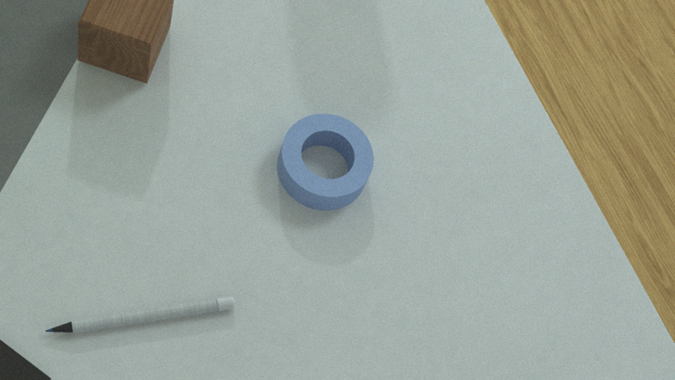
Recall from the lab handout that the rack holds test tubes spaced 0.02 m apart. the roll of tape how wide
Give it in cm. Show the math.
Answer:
Distance ≈ 71.3 cm
Opposite edges: (281, 147), (368, 176)
Size in pixels = sqrt((368 - 281)^2 + (176 - 147)^2) = 92 px
Focal length ≈ 1220 px
Real size = distance * size in pixels / focal length = 71.3 * 92 / 1220 = 5.4 cm
